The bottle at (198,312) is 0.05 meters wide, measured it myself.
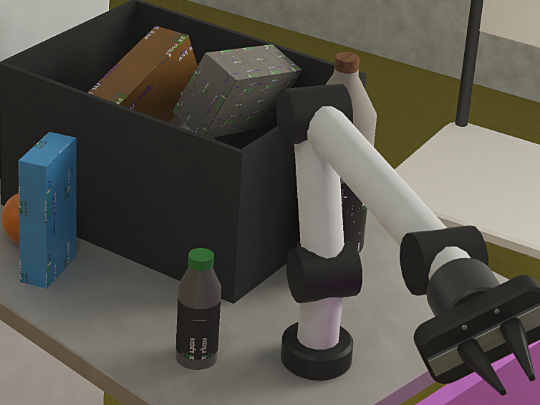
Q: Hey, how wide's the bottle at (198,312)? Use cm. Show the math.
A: Real span = 5.0 cm (your figure)
There's nothing to calculate: the width is 5.0 cm.
